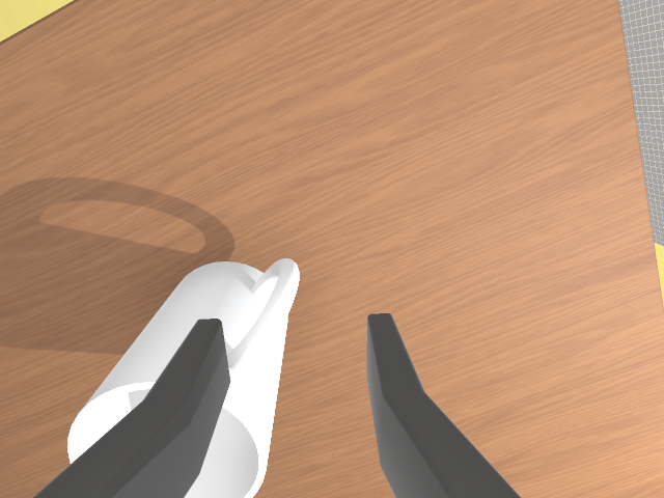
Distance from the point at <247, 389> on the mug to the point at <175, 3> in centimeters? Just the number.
18.5

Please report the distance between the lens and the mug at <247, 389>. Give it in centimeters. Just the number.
15.3

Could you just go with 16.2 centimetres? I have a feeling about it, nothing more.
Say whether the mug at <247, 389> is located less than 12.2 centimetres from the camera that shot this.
No

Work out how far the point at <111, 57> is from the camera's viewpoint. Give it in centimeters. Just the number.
19.6

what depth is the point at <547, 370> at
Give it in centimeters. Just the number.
27.6

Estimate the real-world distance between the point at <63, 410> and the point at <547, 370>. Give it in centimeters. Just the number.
34.8

